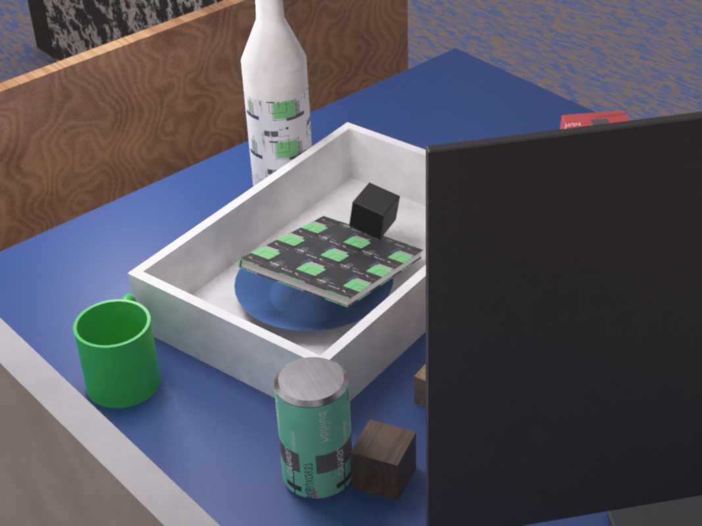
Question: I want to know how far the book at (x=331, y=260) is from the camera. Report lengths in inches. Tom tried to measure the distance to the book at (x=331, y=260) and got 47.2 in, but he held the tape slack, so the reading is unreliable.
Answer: Approximately 53 in.

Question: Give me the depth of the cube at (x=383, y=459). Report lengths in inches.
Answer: Approximately 44.4 in.

